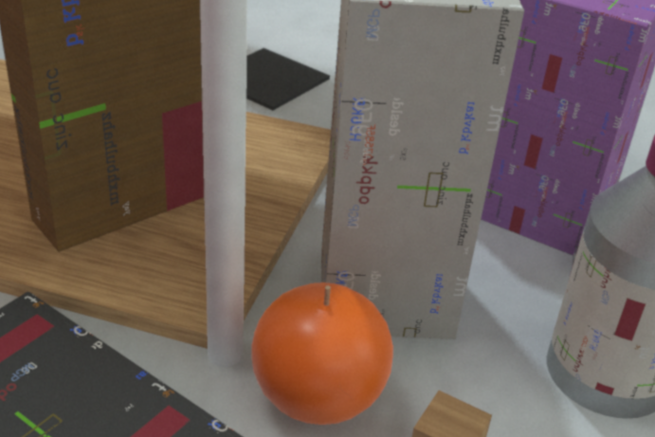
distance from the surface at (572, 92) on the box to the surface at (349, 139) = 161 millimetres
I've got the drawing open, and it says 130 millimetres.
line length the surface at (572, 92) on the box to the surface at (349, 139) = 130 millimetres
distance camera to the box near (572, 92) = 401 millimetres
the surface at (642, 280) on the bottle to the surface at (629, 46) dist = 113 millimetres
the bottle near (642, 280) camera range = 320 millimetres
